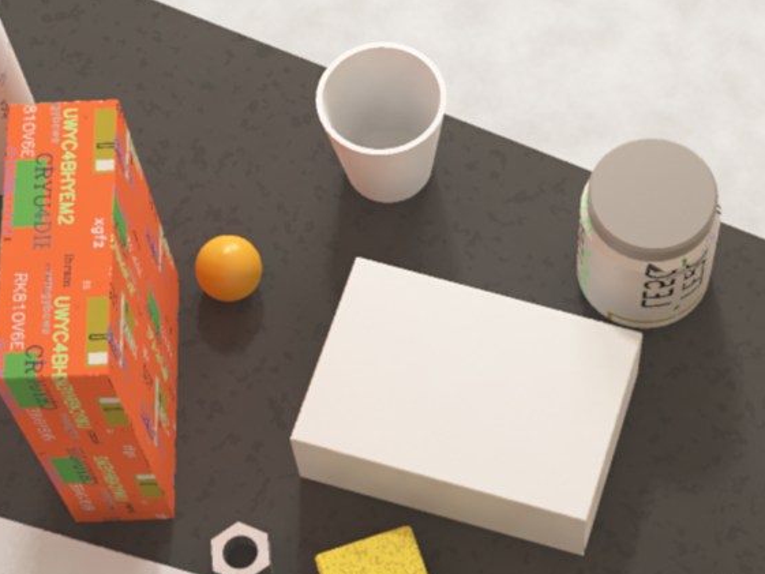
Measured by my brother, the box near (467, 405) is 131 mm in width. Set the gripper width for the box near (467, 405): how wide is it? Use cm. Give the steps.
Actual span ≈ 13.1 cm (given)
So the width is 13.1 cm.
